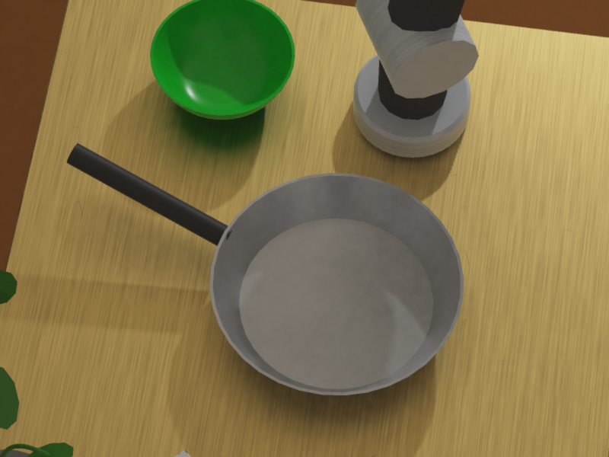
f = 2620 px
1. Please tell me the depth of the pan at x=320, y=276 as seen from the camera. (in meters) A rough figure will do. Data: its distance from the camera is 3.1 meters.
3.1 meters.
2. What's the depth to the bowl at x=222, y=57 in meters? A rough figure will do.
3.3 meters.
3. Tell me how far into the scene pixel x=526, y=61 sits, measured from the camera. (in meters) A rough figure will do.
3.3 meters.
